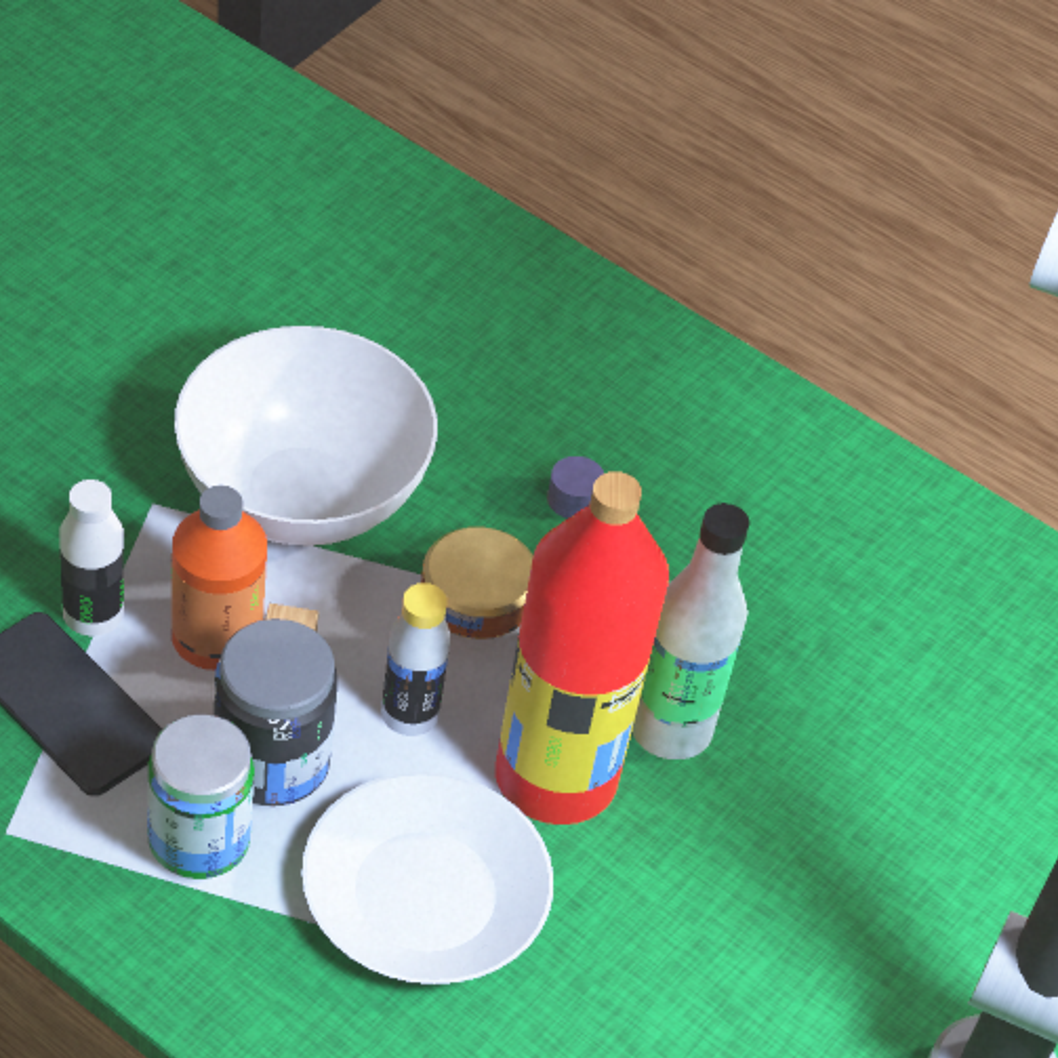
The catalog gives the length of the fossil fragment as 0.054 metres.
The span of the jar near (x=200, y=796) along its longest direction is 0.12 metres.
